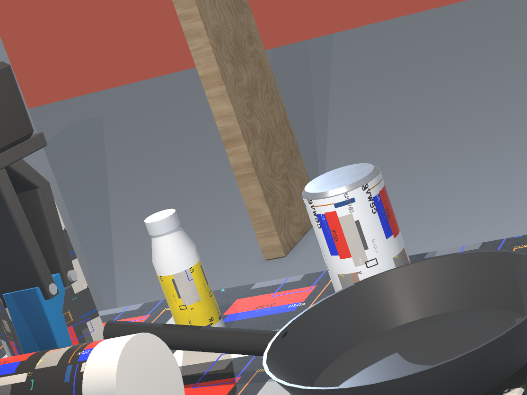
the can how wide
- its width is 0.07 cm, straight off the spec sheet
It looks closer to 0.07 m, so I'd double-check that 0.07 cm.
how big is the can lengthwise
close to 0.11 m
